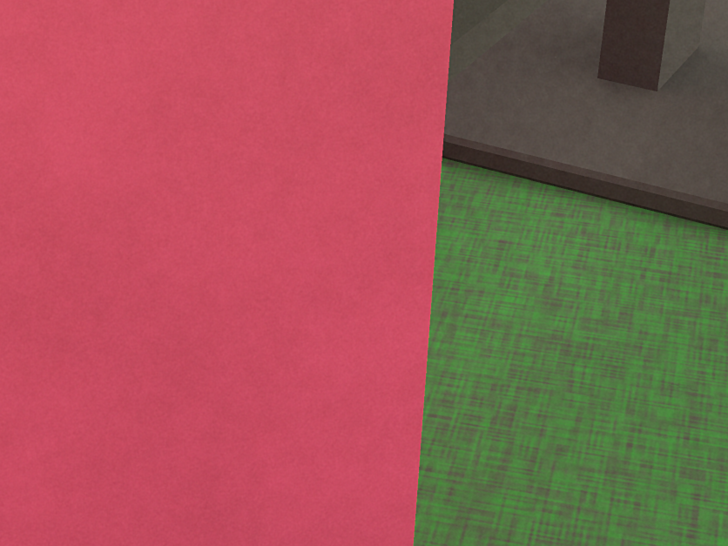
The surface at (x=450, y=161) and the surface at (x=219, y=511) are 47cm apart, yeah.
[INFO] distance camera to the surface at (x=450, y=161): 85.9cm
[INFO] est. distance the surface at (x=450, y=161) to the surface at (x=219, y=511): 47cm
